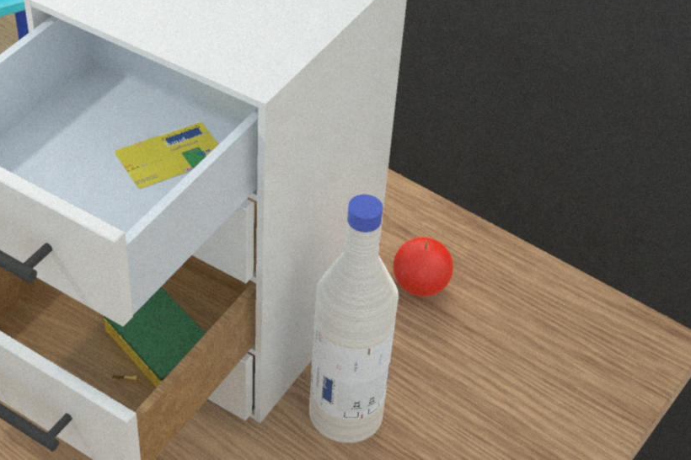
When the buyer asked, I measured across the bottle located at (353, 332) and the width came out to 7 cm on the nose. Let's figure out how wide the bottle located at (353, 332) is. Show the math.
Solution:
Real size = 7.0 cm (given)
So the width is 7.0 cm.
